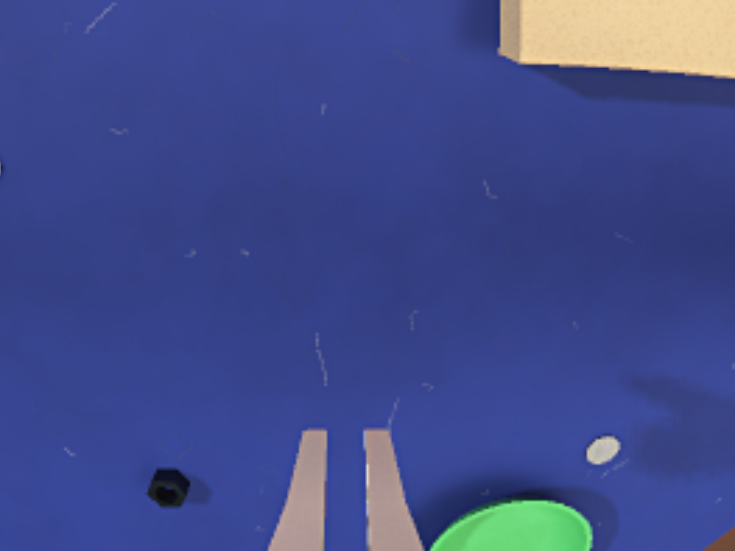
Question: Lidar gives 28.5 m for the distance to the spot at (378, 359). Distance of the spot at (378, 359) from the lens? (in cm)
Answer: I think there's been a mix-up: it looks like 28.5 cm, not 28.5 m.

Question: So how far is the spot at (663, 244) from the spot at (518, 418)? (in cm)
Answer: 10.8 cm.

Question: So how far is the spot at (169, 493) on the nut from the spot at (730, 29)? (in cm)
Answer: 33.6 cm.

